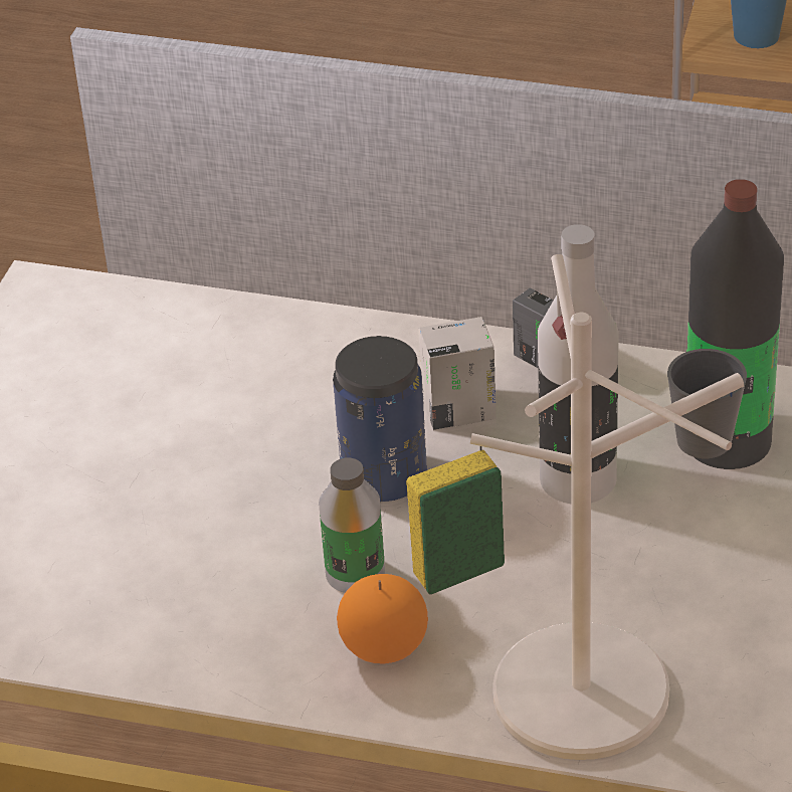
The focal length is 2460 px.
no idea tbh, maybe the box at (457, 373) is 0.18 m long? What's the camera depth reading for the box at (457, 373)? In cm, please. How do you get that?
True span ≈ 10.6 cm
Endpoints: (454, 322), (462, 424)
Span in the image = √((462 − 454)² + (424 − 322)²) = 102 px
Depth = focal length × true span / span in the image = 2460 × 10.6 / 102 = 255.6 cm
